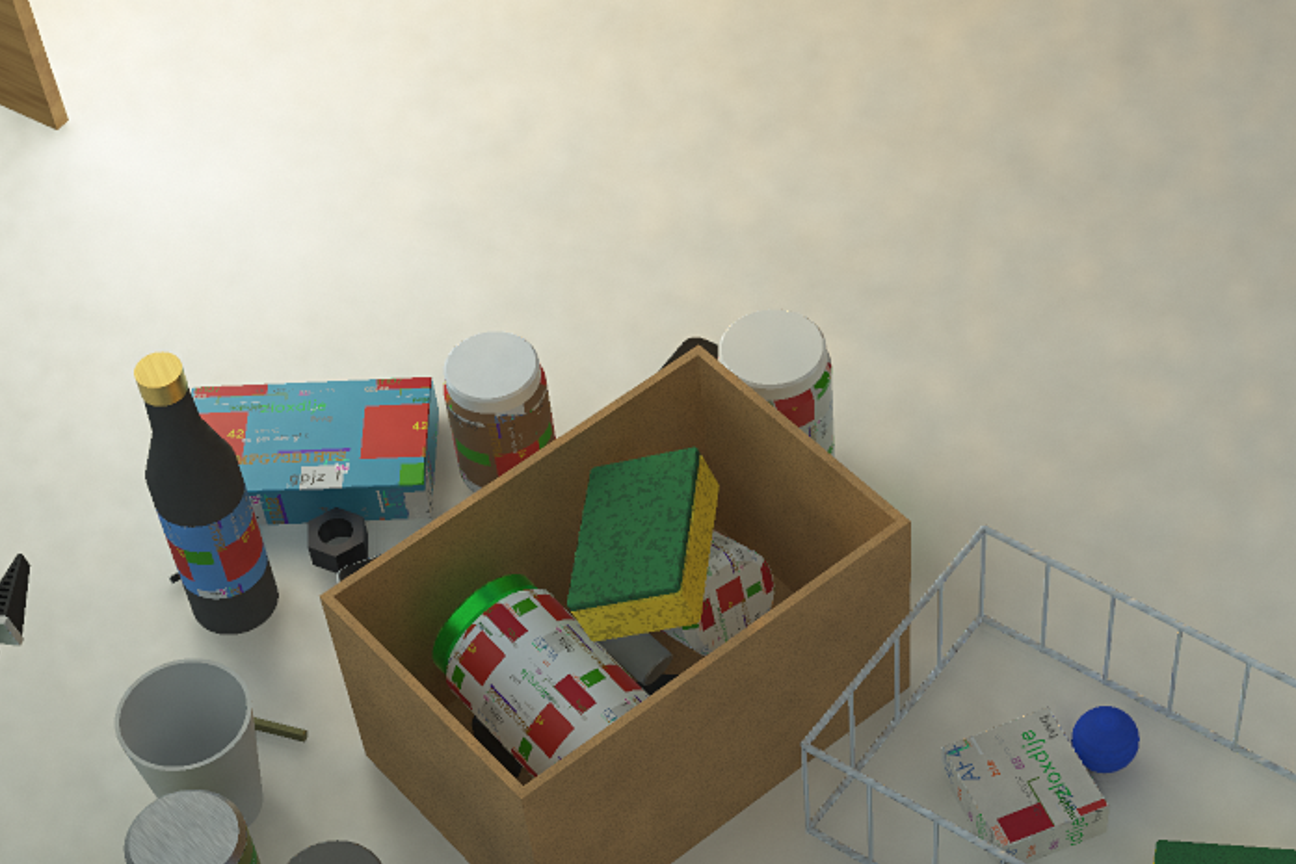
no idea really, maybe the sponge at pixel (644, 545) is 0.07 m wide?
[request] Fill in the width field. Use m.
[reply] 0.08
